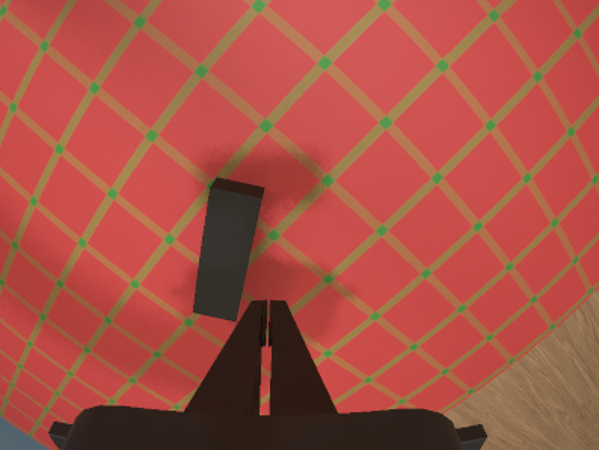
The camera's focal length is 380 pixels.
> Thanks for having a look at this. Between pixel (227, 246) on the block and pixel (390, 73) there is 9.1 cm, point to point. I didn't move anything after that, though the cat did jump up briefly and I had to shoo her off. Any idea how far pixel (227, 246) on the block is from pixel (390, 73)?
9.1 cm
